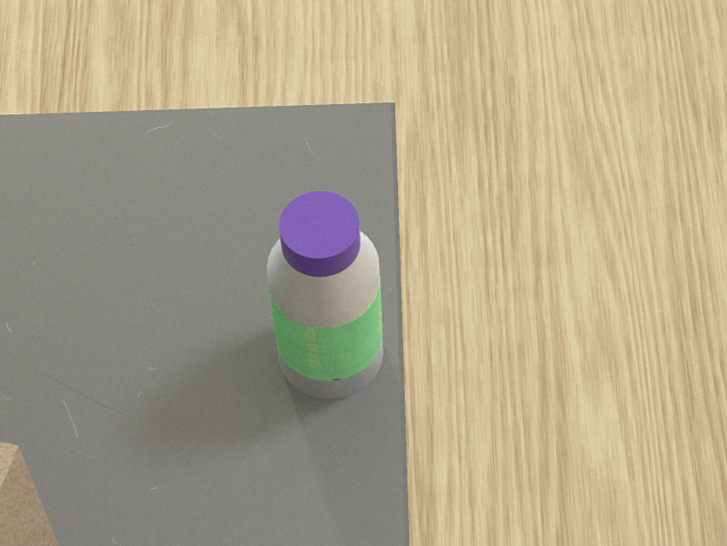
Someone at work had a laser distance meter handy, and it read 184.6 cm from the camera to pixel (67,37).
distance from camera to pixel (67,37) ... 184.6 cm.
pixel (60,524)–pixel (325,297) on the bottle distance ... 14.2 cm.
